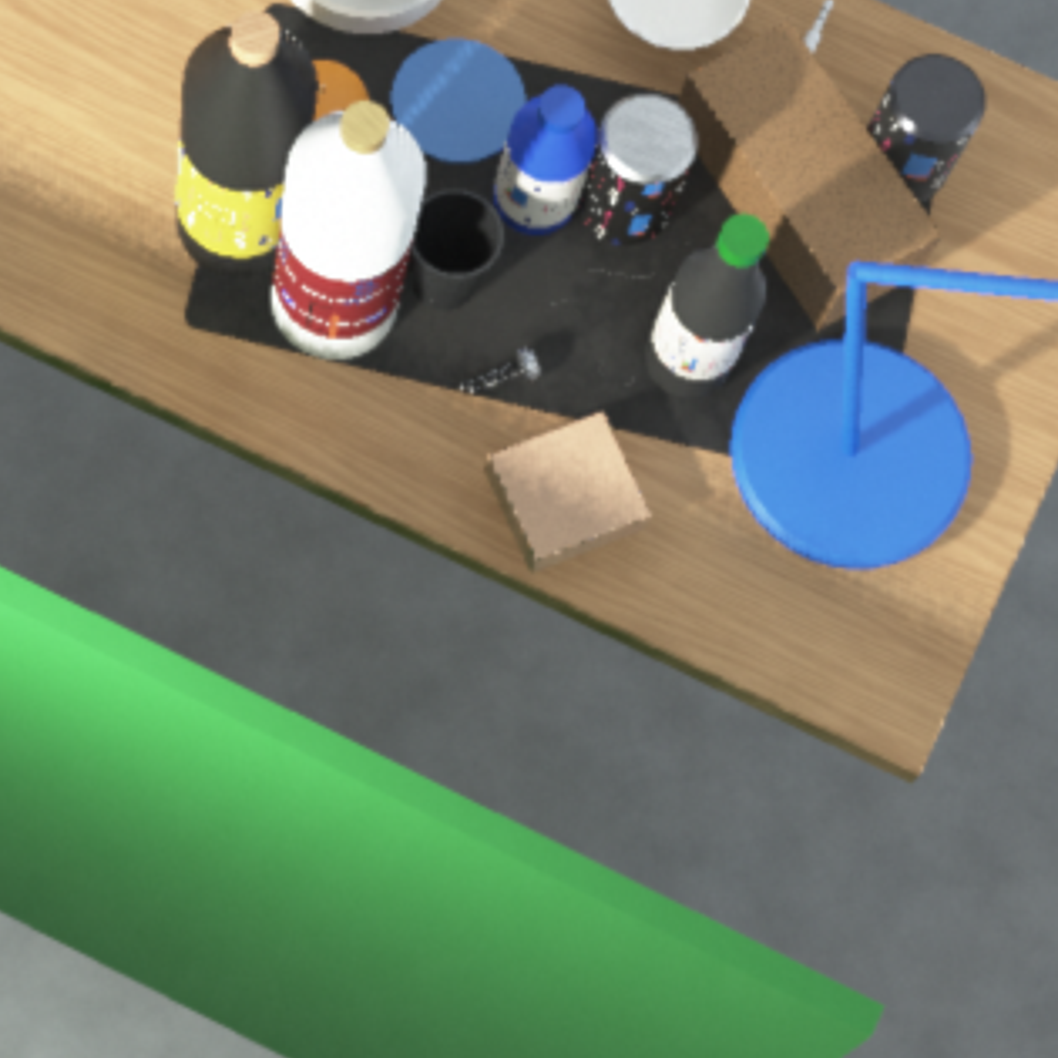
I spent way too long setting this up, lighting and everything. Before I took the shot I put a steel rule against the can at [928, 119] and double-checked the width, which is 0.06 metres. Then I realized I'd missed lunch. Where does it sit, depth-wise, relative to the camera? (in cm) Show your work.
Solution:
Actual span: about 6.0 cm (as stated)
Edge pixels: (885, 98), (966, 146)
Span in the image = sqrt((966 - 885)^2 + (146 - 98)^2) = 94 px
Focal length: about 3480 px
Distance = focal length * actual span / span in the image = 3480 * 6.0 / 94 = 222.1 cm
